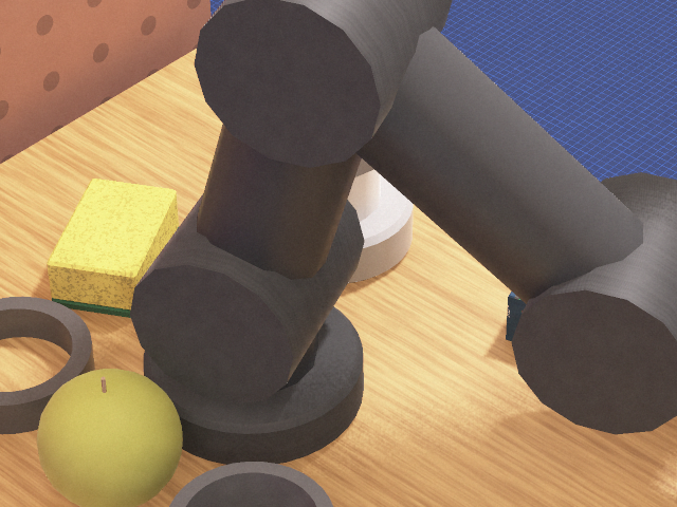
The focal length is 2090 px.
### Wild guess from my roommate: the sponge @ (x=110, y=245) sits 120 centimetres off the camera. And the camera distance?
134 centimetres.

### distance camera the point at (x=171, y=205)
138 centimetres.

